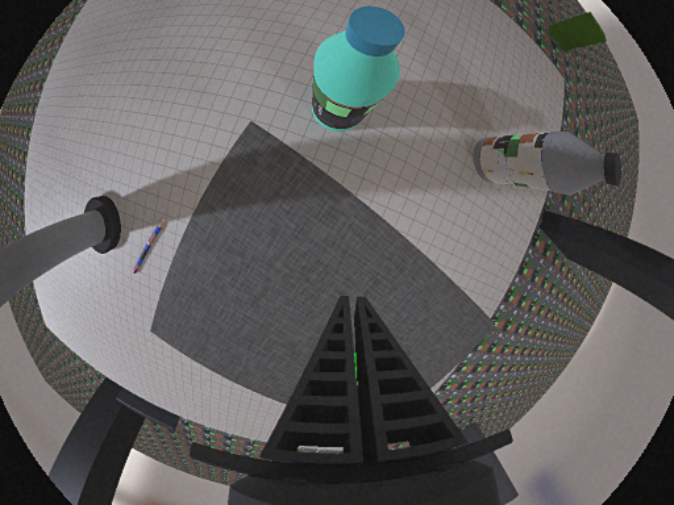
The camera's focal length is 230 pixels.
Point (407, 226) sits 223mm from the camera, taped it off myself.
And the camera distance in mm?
223
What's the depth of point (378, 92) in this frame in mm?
98
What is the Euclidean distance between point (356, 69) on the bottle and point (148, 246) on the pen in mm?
254
